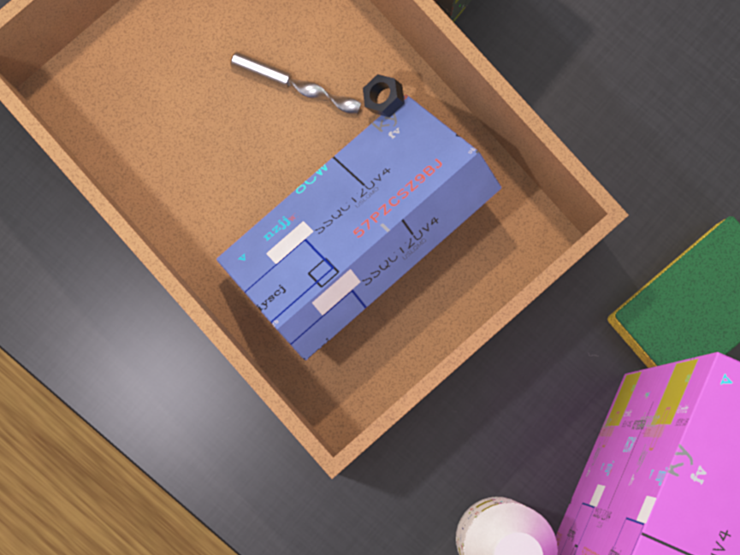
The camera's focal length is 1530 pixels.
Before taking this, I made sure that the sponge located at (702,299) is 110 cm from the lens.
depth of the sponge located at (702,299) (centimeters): 110
